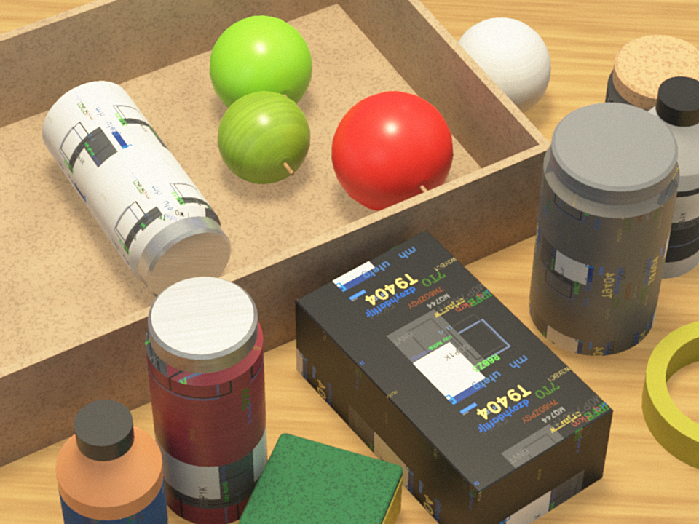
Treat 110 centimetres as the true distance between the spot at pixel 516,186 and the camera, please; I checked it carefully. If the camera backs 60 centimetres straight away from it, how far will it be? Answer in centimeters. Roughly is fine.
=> That would be 170 centimetres.
